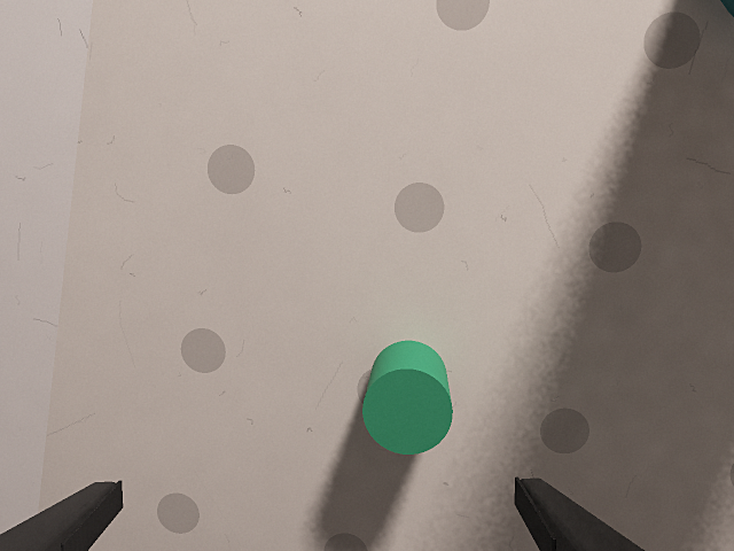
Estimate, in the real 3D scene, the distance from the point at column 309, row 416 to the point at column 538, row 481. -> Going straight from the point at column 309, row 416 to the point at column 538, row 481 covers 7 centimeters.
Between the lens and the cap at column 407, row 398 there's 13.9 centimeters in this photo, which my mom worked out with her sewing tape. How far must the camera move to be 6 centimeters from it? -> That would be 7.9 centimeters.
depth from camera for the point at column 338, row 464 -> The distance between the lens and the point at column 338, row 464 is 17.2 centimeters.
